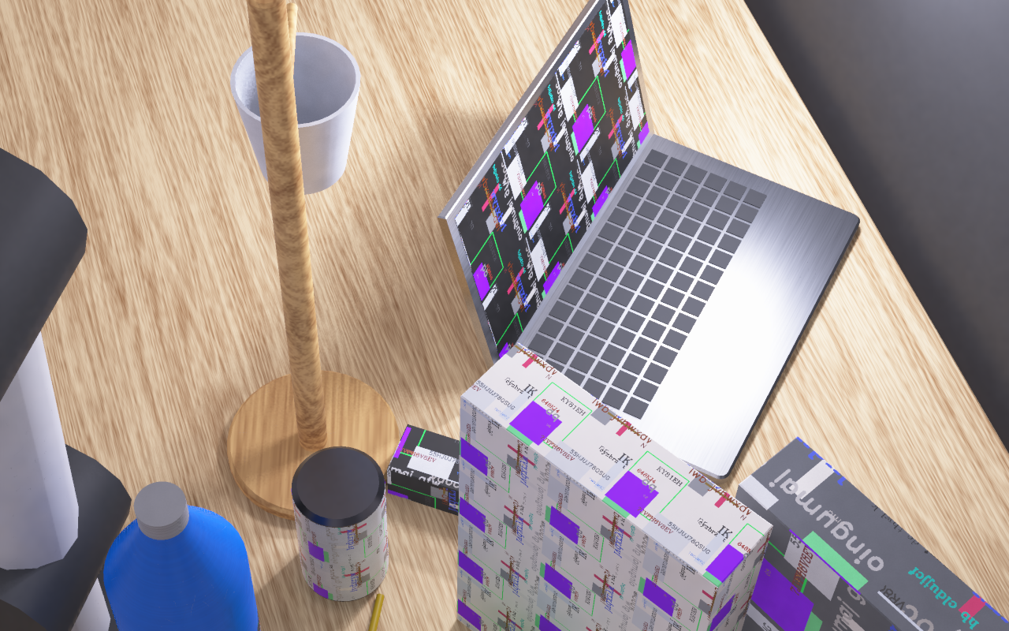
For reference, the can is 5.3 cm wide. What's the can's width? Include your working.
True size = 5.3 cm (as stated)
So the width is 5.3 cm.
